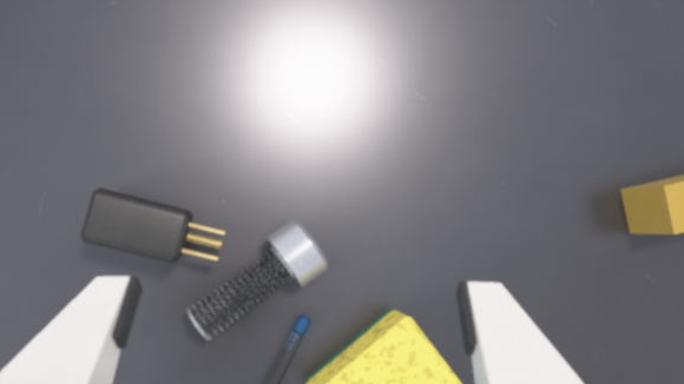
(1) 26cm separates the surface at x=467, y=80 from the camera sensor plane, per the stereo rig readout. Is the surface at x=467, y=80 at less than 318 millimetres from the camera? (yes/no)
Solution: yes
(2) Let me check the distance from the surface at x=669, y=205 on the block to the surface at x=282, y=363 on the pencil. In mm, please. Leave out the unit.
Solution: 171
